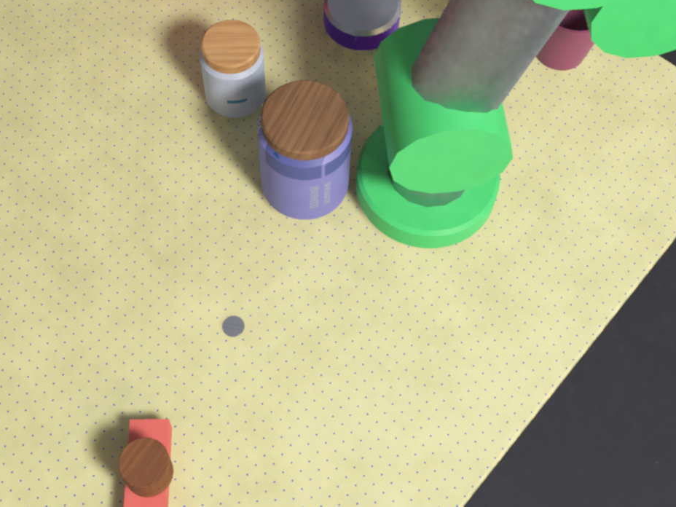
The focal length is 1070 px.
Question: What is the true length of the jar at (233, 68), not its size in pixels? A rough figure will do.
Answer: 10cm.

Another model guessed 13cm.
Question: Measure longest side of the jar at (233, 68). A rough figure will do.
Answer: 10cm.

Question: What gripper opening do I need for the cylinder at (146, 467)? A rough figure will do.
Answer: 4cm.

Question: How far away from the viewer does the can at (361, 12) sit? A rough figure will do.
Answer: 117cm.

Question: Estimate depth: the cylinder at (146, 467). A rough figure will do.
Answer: 89cm.

